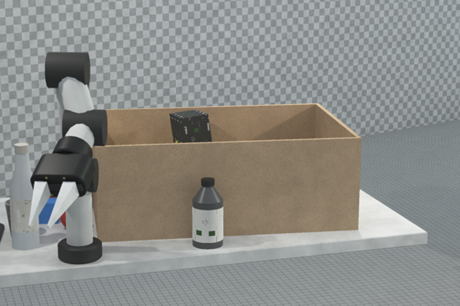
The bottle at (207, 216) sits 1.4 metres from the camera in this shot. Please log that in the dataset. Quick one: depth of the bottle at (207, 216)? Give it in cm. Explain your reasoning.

Distance from the camera = 140.0 cm (your figure)
There's nothing to calculate: the depth is 140.0 cm.
